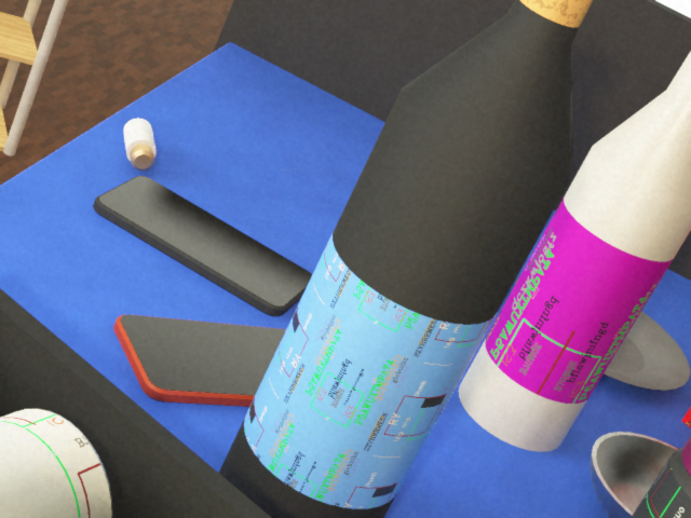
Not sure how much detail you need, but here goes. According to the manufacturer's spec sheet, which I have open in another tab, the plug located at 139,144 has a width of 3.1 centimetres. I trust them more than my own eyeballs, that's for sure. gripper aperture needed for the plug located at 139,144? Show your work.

Physical span = 3.1 cm, as given
So the width is 3.1 cm.
